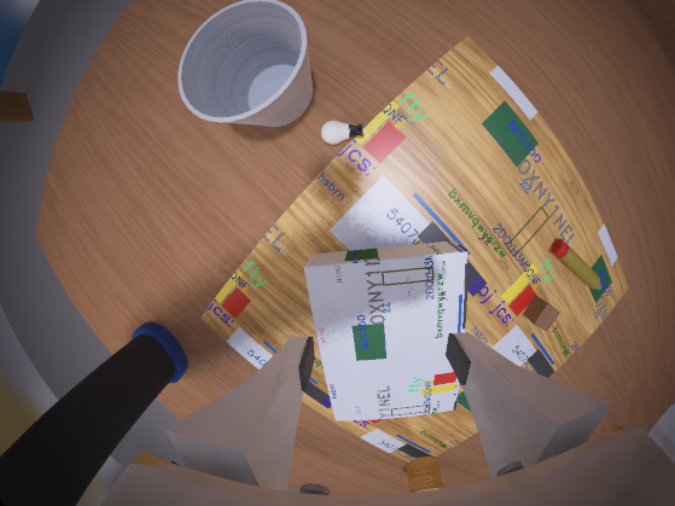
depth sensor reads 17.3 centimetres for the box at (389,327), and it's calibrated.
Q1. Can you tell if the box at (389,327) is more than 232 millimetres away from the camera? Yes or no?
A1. no

